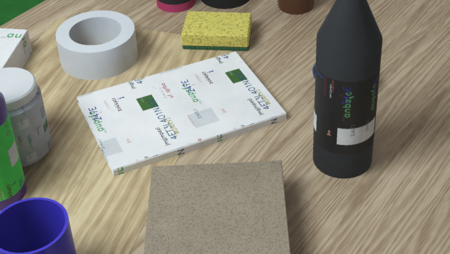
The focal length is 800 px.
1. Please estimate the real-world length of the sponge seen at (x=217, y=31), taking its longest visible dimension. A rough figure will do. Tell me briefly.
Maybe 10 cm.
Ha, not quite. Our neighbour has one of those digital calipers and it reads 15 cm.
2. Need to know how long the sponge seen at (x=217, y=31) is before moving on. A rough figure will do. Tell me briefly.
15 cm end to end.
